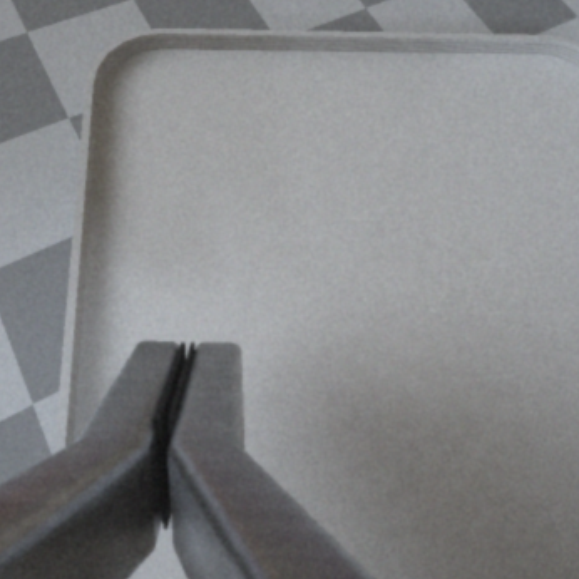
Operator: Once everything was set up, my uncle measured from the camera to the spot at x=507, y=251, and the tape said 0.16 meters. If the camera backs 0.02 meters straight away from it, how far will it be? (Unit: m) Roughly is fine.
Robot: 0.18 meters
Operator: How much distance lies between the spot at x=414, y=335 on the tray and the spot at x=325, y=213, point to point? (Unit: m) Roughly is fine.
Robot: 0.04 meters
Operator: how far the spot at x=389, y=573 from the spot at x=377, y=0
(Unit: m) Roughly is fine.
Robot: 0.19 meters
